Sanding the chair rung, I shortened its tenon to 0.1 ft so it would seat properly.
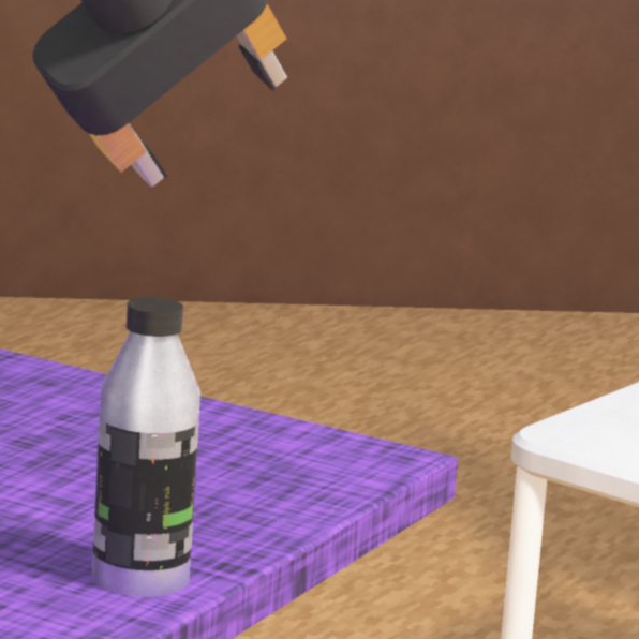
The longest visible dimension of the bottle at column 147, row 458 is 0.5 ft.
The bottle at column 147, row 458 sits 4.6 ft from the camera.
